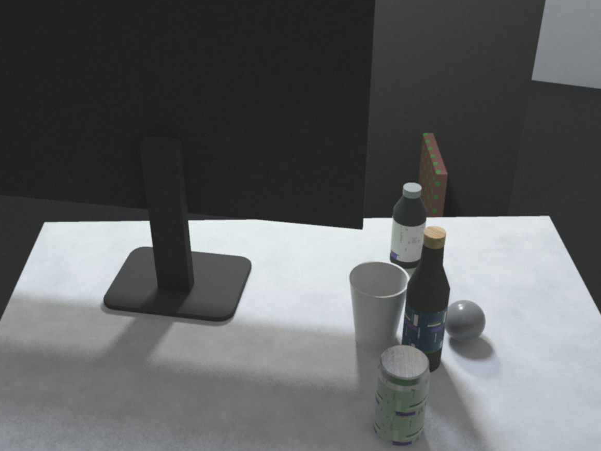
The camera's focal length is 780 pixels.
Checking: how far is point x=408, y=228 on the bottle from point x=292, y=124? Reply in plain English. About 312 millimeters, straight-line.
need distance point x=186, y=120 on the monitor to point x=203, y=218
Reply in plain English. That's roughly 1799 millimeters.
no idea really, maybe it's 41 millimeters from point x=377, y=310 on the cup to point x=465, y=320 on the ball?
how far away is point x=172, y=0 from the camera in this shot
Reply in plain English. Roughly 1037 millimeters.
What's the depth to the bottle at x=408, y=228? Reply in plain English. Close to 1304 millimeters.
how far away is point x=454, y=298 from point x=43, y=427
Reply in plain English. 662 millimeters or so.
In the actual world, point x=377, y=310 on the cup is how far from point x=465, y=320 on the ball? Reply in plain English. Roughly 139 millimeters in a straight line.
